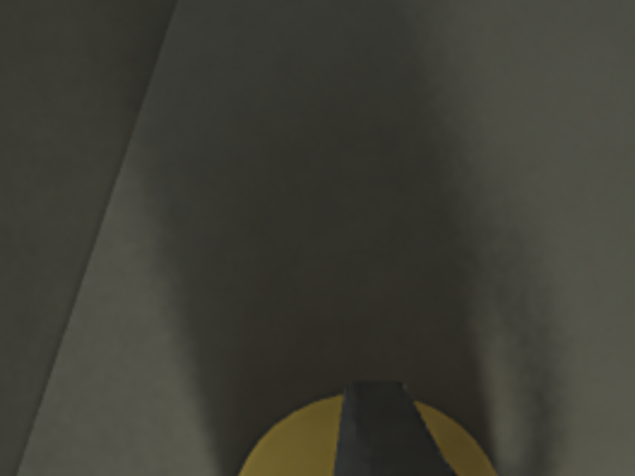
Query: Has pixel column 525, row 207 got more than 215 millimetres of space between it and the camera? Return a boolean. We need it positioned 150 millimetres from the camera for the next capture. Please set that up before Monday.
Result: True.
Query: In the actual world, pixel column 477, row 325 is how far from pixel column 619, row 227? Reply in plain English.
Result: Somewhere around 51 millimetres.
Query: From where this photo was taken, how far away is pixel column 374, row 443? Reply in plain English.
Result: I'd estimate 145 millimetres.
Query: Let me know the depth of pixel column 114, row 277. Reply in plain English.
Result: I'd estimate 330 millimetres.
